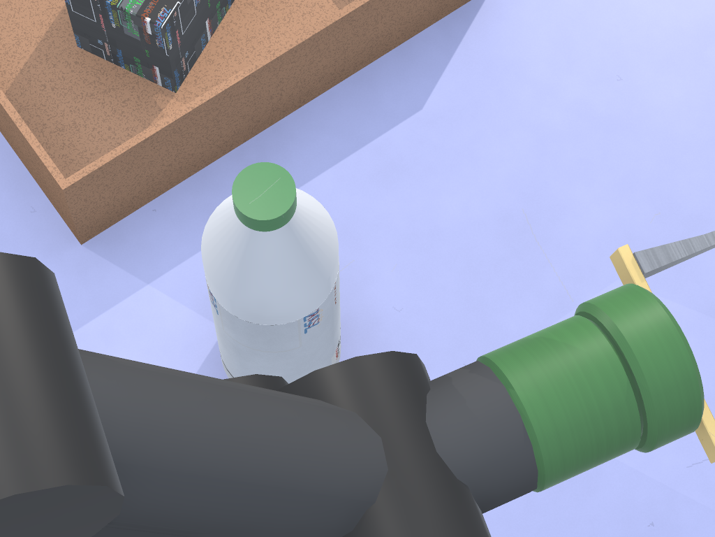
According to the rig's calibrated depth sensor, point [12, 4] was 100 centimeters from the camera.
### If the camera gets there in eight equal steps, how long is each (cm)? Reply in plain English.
It works out to 12.5 centimeters.

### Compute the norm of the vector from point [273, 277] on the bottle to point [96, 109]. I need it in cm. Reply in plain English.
It comes to 22.9 centimeters.

